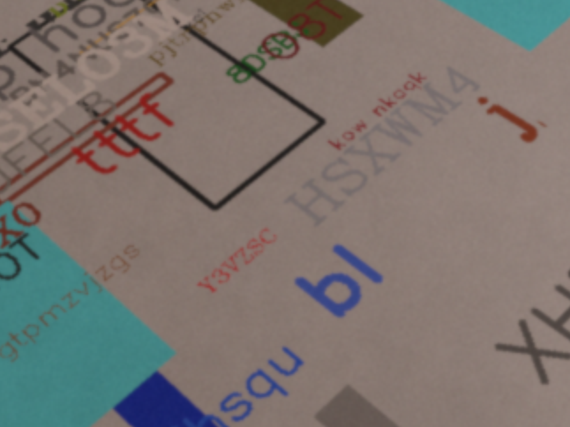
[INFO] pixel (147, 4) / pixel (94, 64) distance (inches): 0.7
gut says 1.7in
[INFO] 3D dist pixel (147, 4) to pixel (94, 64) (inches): 0.7
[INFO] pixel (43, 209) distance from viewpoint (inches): 7
